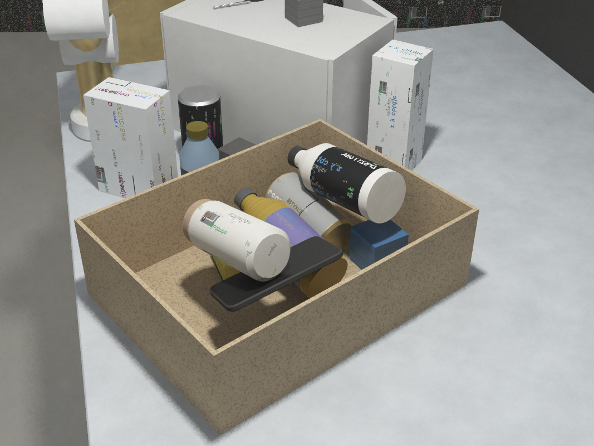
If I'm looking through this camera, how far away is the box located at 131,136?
116.9cm
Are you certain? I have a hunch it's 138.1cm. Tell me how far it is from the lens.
116.9cm
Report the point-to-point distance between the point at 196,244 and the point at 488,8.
350cm
